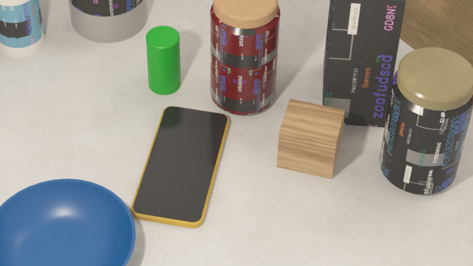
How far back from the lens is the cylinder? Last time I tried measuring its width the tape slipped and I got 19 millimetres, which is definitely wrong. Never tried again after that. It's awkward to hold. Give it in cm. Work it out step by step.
True size ~ 3.4 cm
Endpoints: (147, 60), (180, 59)
Size in pixels = sqrt((180 - 147)**2 + (60 - 59)**2) = 33 px
Focal length ~ 1060 px
Depth = focal length * true size / size in pixels = 1060 * 3.4 / 33 = 109.2 cm
